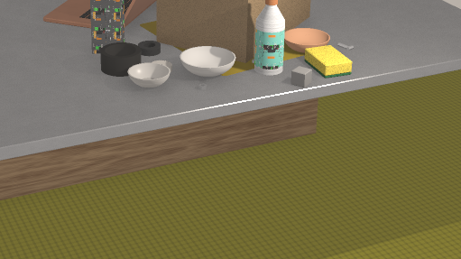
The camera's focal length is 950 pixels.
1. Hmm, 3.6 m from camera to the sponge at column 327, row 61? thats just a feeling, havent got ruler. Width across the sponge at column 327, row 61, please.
The sponge at column 327, row 61 has a width of 0.1 m.
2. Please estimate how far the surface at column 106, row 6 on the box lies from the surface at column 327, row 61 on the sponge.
The 3D distance between the surface at column 106, row 6 on the box and the surface at column 327, row 61 on the sponge comes to 0.6 m.
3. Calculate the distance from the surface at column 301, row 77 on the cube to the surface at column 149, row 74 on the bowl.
Straight-line distance, the surface at column 301, row 77 on the cube to the surface at column 149, row 74 on the bowl: 0.4 m.
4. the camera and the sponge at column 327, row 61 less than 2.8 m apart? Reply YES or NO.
YES
